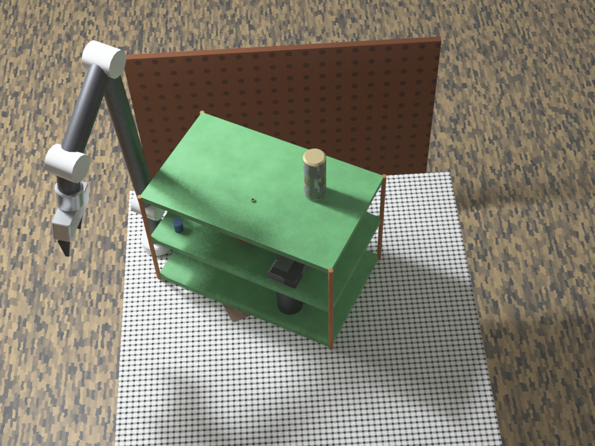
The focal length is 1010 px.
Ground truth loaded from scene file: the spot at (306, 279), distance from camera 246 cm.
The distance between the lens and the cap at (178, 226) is 253 cm.
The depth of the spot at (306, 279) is 246 cm.
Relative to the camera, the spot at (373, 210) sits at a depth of 281 cm.
